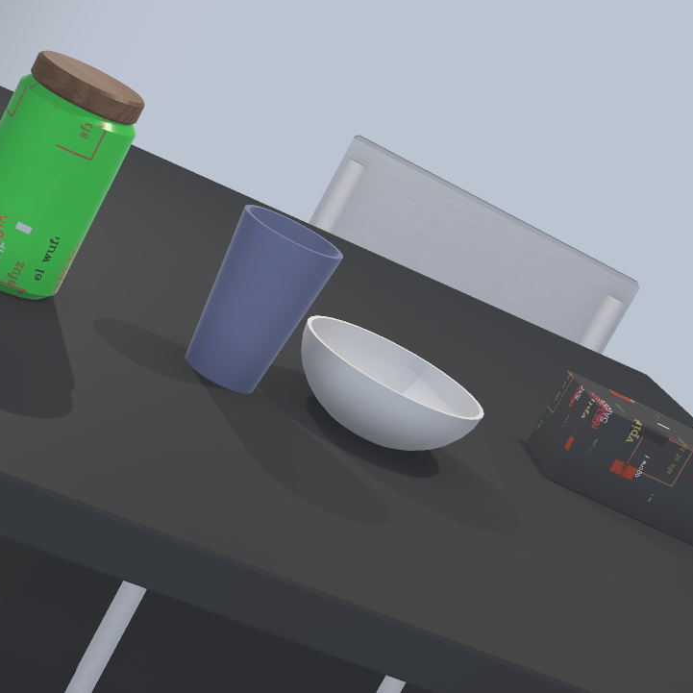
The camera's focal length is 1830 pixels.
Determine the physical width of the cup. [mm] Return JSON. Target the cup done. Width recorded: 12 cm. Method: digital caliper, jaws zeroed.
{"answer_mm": 120}
